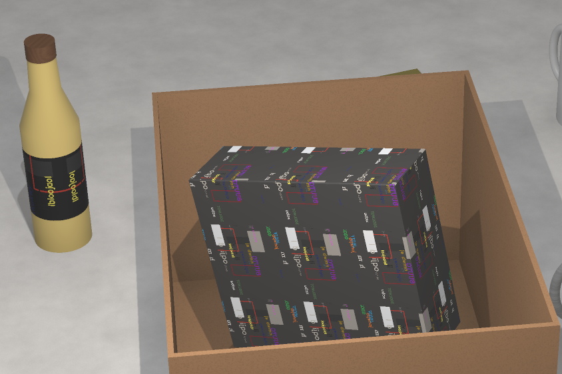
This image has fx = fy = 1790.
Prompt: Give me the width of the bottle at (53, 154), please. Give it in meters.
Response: 0.06m

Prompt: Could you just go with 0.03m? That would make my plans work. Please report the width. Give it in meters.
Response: 0.06m

